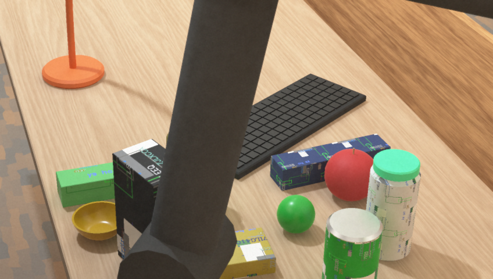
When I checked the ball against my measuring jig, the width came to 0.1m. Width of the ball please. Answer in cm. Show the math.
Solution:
Physical size ≈ 10.0 cm (your figure)
There's nothing to calculate: the width is 10.0 cm.
